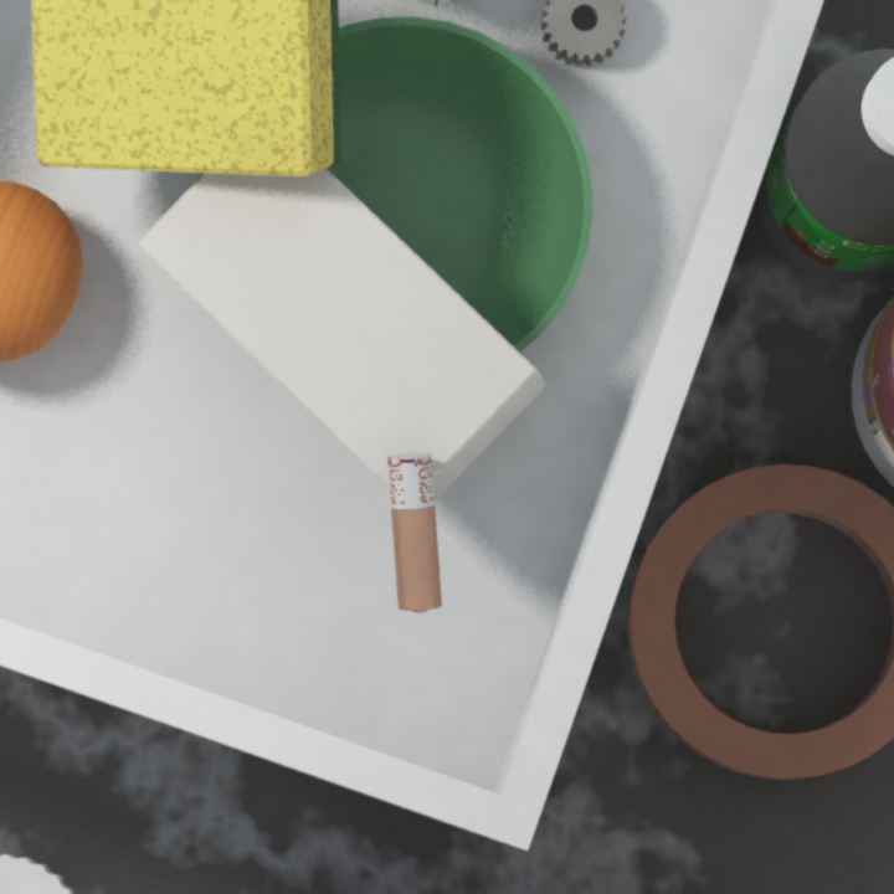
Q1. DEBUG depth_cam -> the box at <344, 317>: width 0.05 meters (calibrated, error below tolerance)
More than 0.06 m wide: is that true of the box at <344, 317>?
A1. no

